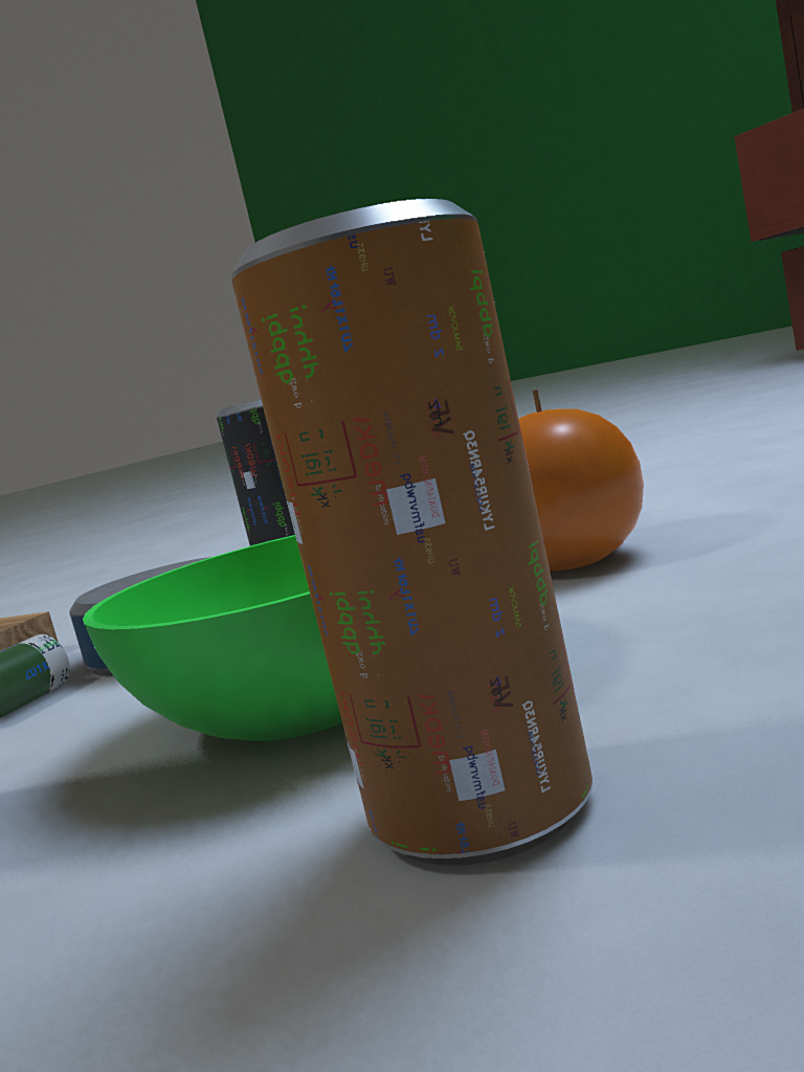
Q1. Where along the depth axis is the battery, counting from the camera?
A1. Roughly 40 cm

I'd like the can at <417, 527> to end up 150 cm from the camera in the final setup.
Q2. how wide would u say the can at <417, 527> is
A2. Roughly 5 cm

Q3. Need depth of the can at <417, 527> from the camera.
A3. Roughly 18 cm

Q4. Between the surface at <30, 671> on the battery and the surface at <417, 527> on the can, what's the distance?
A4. Roughly 29 cm

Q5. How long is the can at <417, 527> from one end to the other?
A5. Roughly 13 cm

